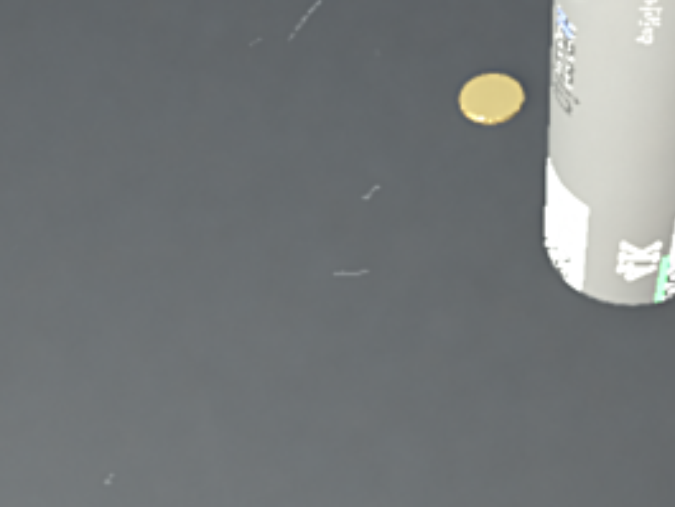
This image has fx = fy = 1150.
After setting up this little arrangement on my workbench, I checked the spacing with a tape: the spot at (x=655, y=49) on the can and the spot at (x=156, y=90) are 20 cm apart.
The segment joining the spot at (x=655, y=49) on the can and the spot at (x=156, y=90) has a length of 20 cm.
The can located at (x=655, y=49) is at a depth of 24 cm.
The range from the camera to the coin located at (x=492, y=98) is 37 cm.
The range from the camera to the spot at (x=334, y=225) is 35 cm.
